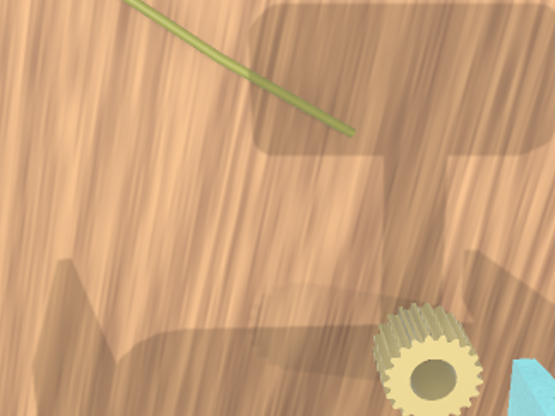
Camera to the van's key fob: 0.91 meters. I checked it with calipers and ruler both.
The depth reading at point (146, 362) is 0.295 meters.
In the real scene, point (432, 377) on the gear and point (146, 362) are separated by 0.092 meters, point to point.
